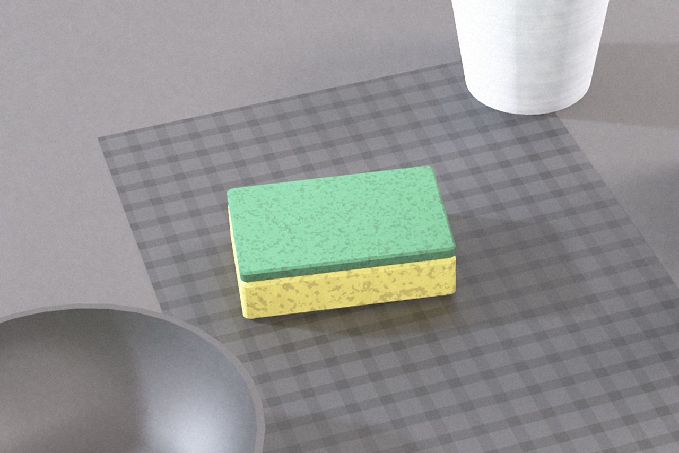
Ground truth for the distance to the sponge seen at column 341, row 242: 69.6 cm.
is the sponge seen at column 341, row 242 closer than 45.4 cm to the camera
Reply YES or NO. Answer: NO
